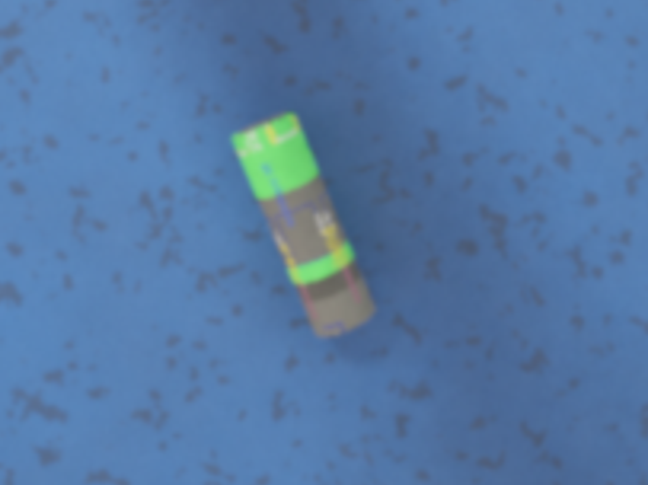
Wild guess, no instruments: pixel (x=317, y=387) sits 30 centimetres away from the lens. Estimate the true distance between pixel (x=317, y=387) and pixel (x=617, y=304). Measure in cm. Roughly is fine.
Approximately 10 centimetres
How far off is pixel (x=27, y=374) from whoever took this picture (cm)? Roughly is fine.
Approximately 36 centimetres
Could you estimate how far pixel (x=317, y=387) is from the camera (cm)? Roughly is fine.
Approximately 35 centimetres
